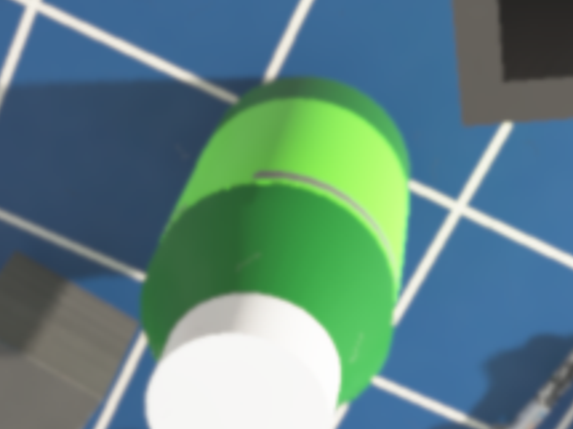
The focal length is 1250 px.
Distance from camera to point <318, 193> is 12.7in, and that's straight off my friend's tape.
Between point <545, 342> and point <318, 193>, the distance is 5.6in.
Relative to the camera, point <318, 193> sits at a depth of 12.7in.
